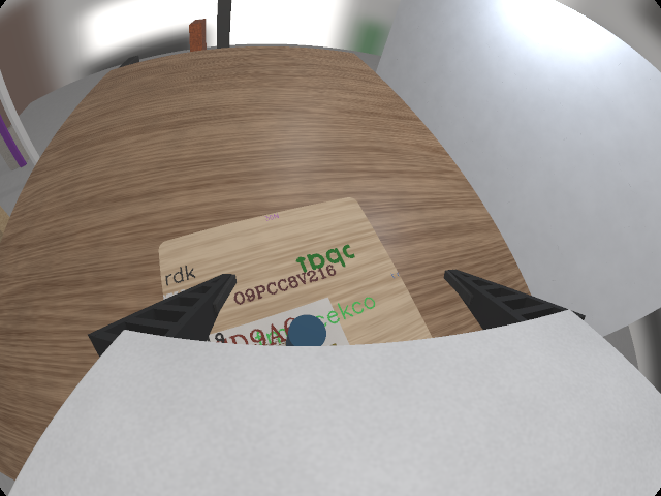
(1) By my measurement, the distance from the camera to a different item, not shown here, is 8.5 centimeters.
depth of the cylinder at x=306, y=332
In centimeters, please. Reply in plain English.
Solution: Its depth is about 19.4 cm.
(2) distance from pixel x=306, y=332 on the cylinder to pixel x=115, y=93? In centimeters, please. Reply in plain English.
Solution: About 77.3 cm, straight-line.
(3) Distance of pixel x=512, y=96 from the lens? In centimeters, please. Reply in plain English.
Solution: 39 cm, roughly.
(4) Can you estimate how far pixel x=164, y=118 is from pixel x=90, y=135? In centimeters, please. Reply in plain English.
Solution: Straight line: 18.9 cm.
